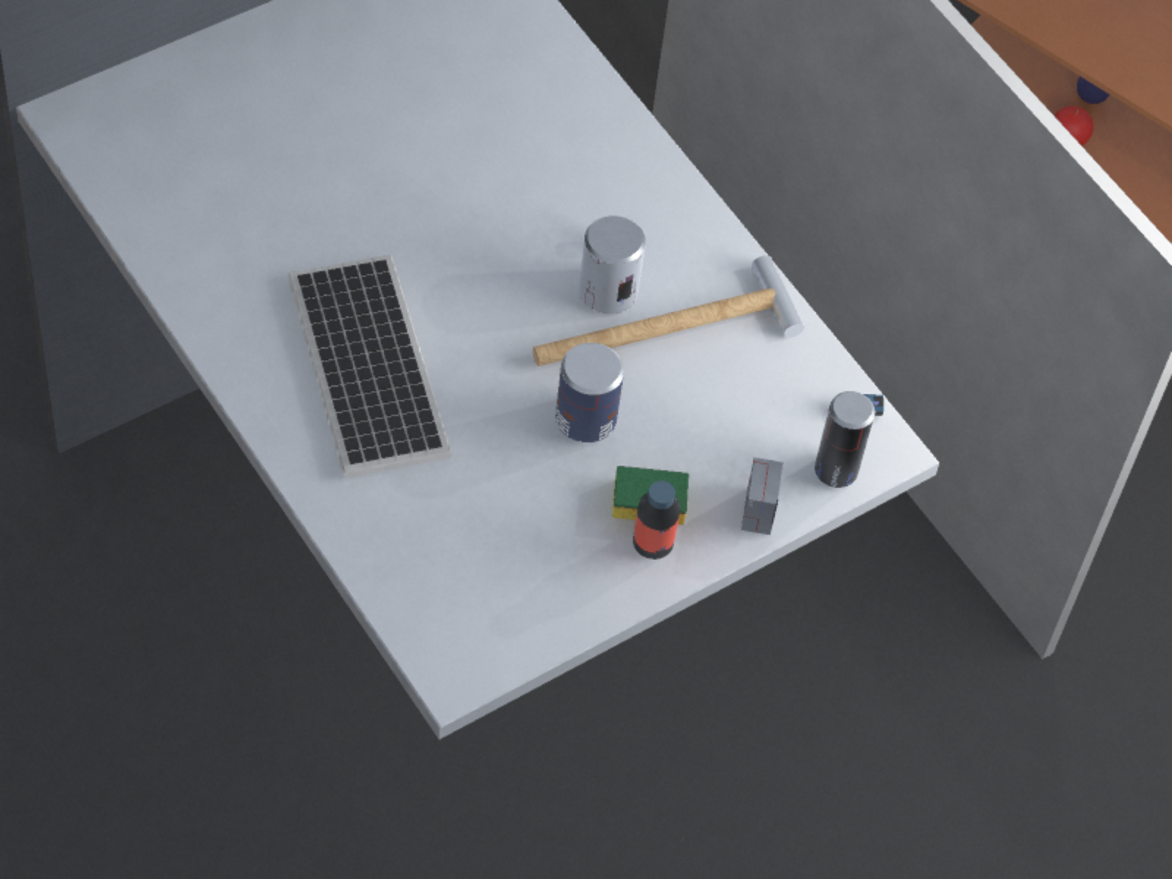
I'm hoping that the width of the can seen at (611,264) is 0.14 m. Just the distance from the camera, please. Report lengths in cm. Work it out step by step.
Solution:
Actual span ≈ 7.1 cm
Opposite edges: (582, 260), (640, 269)
Span in the image = √((640 − 582)² + (269 − 260)²) = 59 px
Focal length ≈ 2860 px
Depth = focal length × actual span ÷ span in the image = 2860 × 7.1 ÷ 59 = 344.2 cm
